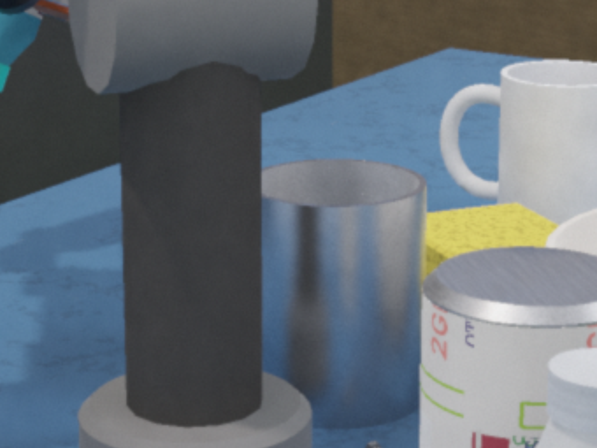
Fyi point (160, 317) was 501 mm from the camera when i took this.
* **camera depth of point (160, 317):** 501 mm.
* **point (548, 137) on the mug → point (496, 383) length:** 329 mm.
